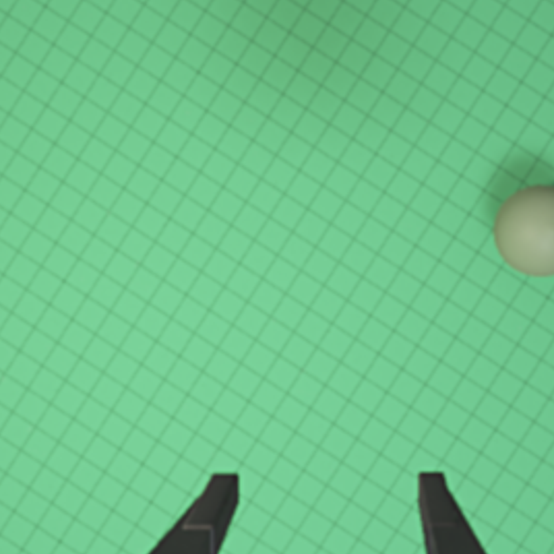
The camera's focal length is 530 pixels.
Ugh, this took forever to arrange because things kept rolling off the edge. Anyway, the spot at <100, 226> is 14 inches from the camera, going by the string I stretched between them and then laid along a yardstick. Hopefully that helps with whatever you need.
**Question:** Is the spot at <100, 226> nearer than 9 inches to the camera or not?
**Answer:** no

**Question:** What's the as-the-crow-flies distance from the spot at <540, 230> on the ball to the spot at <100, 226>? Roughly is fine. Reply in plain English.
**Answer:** I get 10 inches.

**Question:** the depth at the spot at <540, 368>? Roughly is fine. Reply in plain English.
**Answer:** The camera is 12 inches from the spot at <540, 368>.

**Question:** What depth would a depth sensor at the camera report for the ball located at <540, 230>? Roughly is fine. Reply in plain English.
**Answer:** 10 inches from the camera.

